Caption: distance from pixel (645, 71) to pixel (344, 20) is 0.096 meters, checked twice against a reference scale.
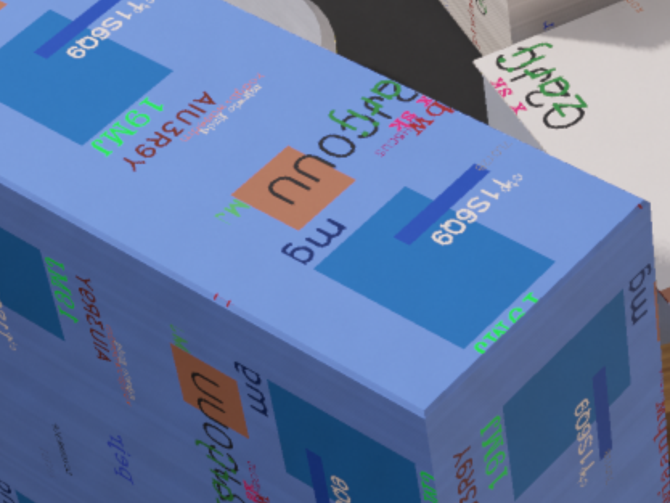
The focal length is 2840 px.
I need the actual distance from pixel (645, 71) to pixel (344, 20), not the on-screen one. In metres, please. 0.096 meters
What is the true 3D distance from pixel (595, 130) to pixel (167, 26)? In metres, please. Around 0.276 meters
